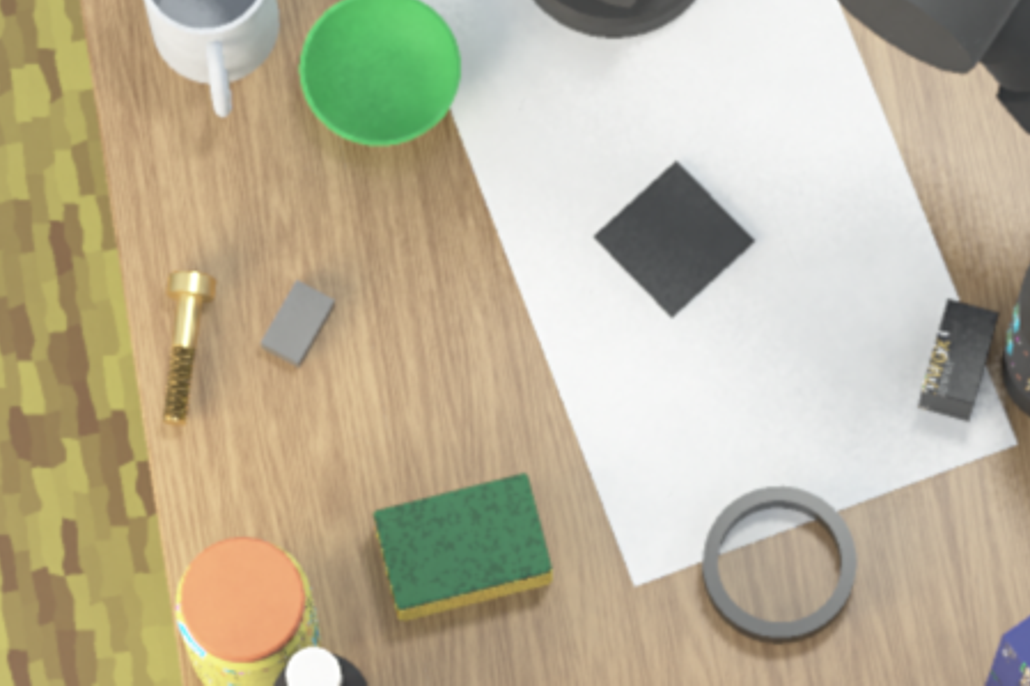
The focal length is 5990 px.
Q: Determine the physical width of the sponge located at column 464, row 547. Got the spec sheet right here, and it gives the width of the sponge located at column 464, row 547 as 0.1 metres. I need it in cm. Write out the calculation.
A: Physical size = 10.0 cm (as stated)
Answer: 10.0 cm
